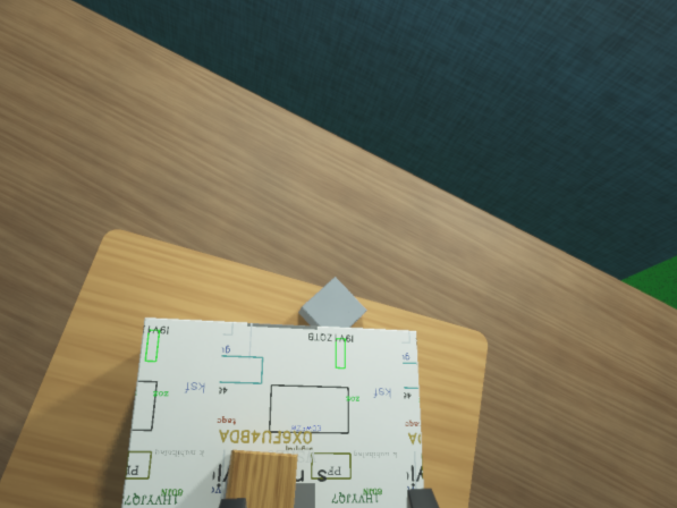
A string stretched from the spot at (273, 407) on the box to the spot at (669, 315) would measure 41 cm.
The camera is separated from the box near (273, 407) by 36 cm.
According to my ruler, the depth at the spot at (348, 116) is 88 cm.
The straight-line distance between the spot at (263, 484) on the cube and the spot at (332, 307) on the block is 18 cm.
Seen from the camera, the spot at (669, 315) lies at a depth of 55 cm.
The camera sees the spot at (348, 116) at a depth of 88 cm.
